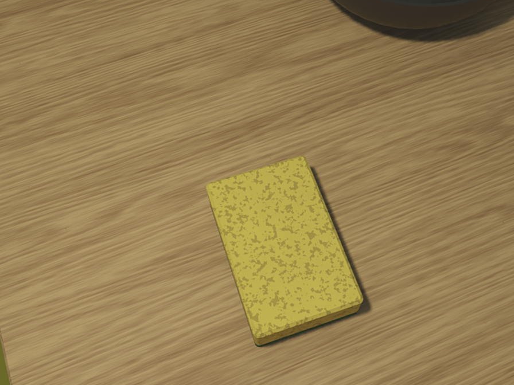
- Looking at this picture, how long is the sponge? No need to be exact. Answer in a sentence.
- Along its longest axis, the sponge measures 11cm.
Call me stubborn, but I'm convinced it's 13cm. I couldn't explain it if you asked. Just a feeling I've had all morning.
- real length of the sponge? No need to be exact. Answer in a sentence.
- The span of the sponge along its longest direction is 11cm.
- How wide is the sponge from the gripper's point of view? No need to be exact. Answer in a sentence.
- In reality, the sponge is 7cm wide.
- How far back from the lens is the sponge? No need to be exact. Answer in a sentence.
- In camera coordinates, the sponge has a depth of 38cm.
